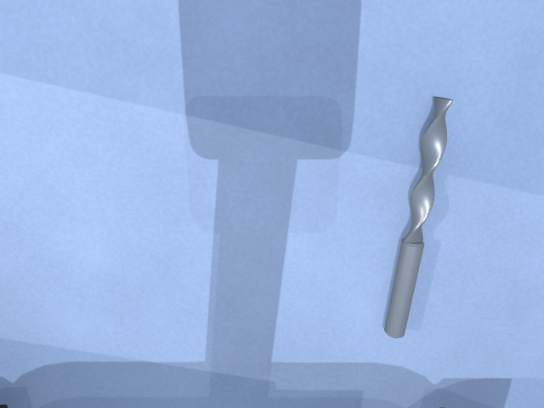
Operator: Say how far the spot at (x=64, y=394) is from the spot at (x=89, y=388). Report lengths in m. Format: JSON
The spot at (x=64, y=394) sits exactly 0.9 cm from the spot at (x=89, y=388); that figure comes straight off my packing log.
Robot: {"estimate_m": 0.009}
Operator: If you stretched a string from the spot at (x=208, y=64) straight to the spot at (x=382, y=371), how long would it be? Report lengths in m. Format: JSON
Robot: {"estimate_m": 0.105}
